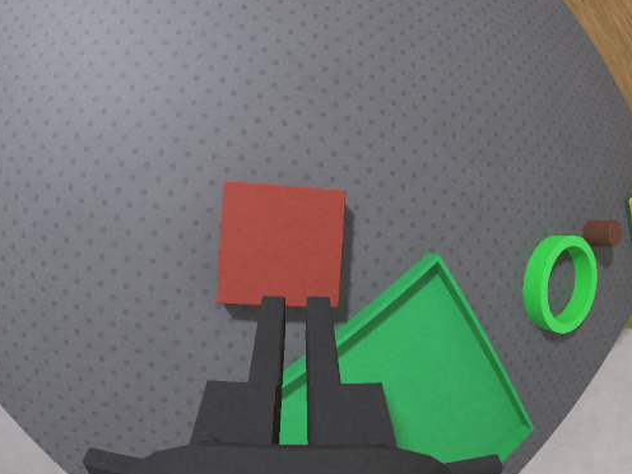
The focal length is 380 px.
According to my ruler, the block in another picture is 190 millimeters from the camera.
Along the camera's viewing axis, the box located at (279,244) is 248 millimeters out.
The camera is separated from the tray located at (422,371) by 299 millimeters.
